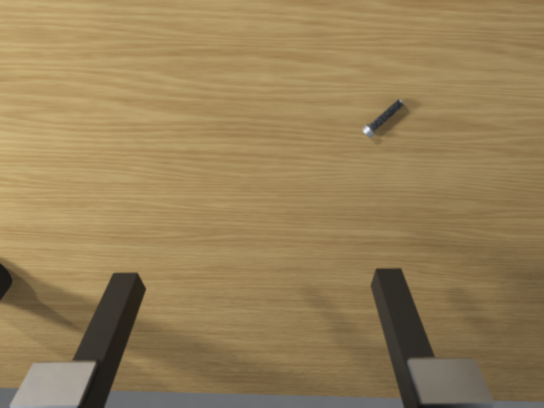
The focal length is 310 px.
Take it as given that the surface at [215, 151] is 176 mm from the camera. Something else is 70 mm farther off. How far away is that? 246 mm
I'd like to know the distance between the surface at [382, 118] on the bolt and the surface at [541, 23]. Around 71 mm
